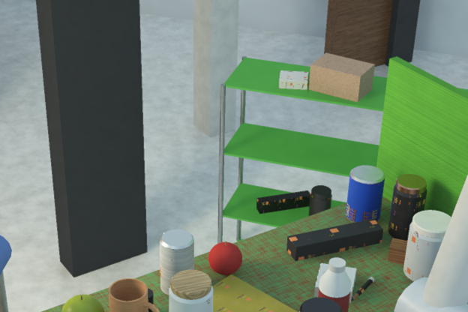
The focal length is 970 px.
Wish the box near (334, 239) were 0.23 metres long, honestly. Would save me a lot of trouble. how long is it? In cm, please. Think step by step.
Depth: about 200.9 cm
Edge pixels: (286, 249), (383, 229)
Apparent span = sqrt((383 - 286)^2 + (249 - 229)^2) = 99 px
True span = depth * apparent span / focal length = 200.9 * 99 / 970 = 20.5 cm
